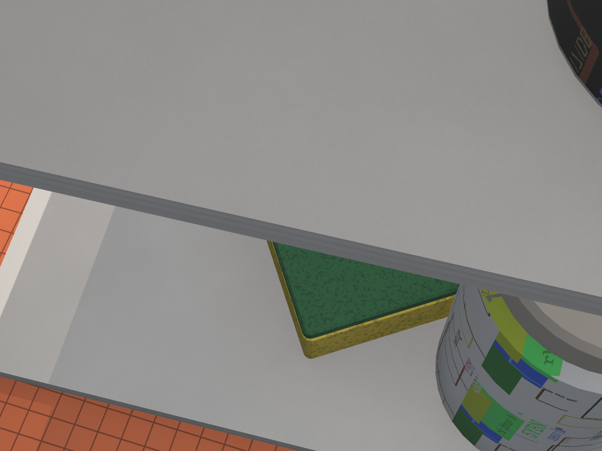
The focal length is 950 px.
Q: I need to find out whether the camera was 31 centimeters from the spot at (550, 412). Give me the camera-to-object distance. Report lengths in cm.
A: 28 centimeters
